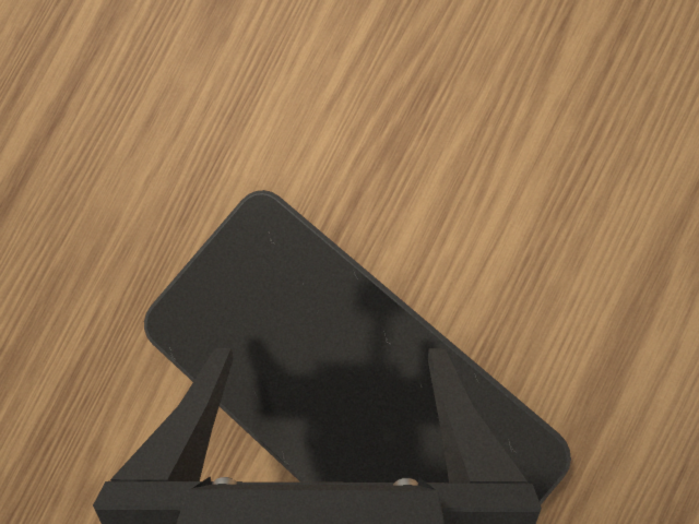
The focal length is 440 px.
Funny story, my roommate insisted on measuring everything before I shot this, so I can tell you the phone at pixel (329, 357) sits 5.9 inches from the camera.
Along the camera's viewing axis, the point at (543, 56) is 6.3 inches out.
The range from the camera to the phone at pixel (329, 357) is 5.9 inches.
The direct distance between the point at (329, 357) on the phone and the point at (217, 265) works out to 2 inches.
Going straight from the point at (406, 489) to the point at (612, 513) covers 4.5 inches.
